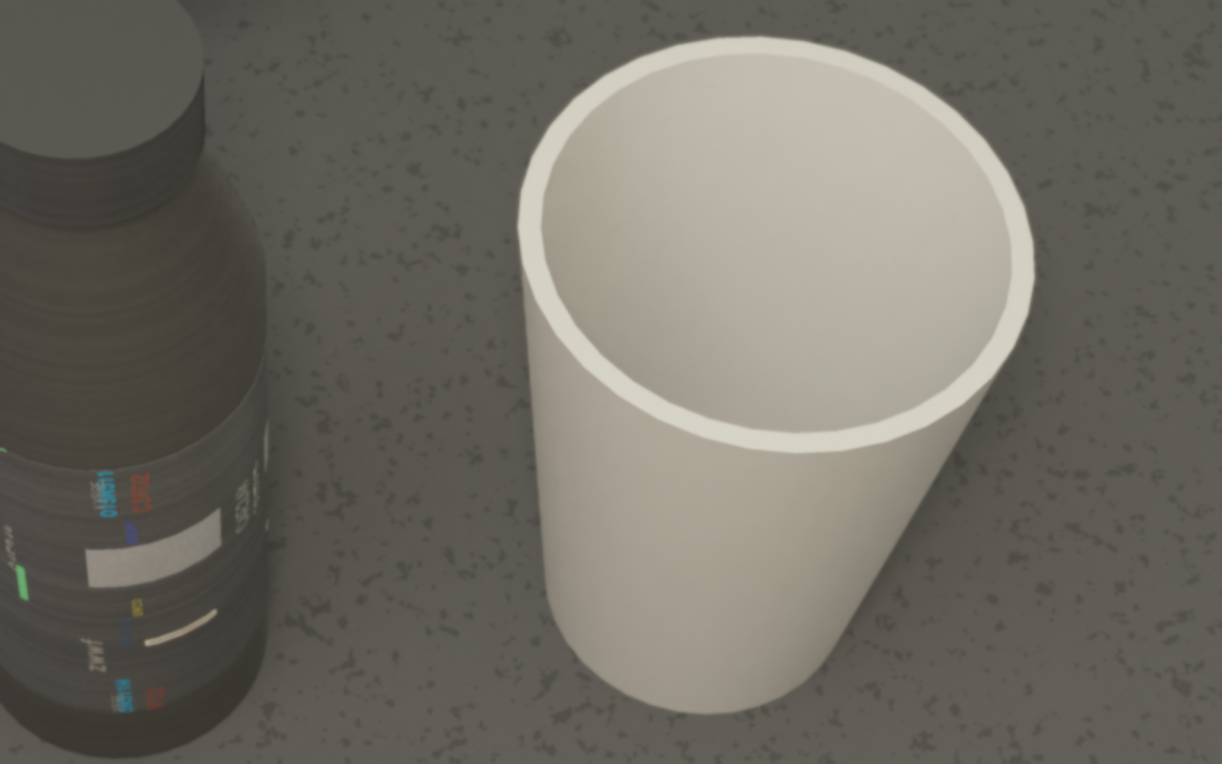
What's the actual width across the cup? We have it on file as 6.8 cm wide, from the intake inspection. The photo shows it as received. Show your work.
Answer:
Actual size = 6.8 cm (your figure)
So the width is 6.8 cm.
